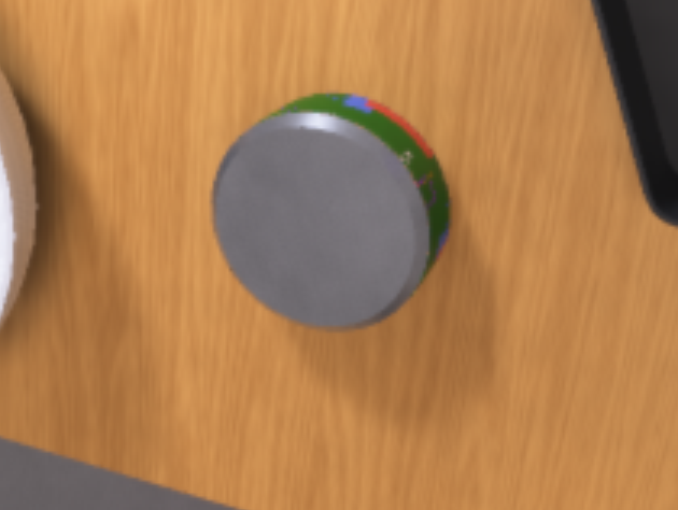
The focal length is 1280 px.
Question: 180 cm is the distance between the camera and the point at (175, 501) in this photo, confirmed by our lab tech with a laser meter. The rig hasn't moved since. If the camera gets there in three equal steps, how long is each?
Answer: Going by the figure you gave, it's 60 cm.

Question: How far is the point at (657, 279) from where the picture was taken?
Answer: That's 45.2 cm.

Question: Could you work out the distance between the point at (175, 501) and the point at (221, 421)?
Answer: 129.3 cm

